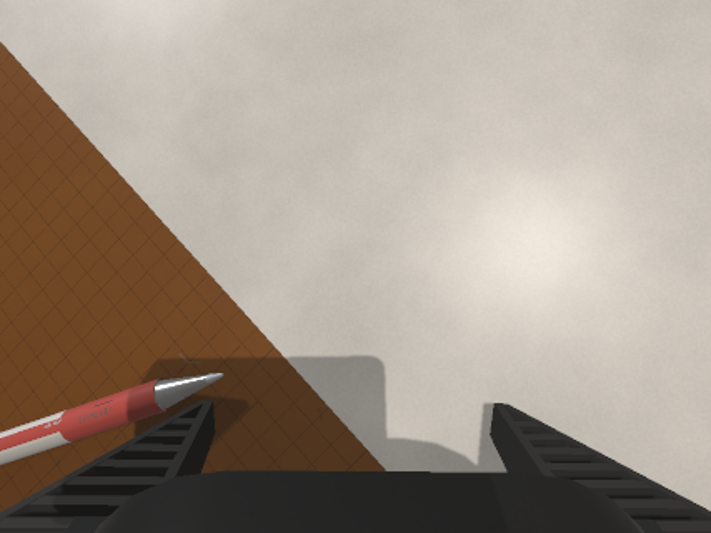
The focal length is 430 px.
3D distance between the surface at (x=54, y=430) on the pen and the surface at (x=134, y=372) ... 2.9 cm
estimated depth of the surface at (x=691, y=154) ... 13.1 cm
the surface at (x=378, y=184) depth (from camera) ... 14.3 cm
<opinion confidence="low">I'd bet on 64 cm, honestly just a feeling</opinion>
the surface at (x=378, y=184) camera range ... 14.3 cm
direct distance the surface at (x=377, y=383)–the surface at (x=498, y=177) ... 7.5 cm
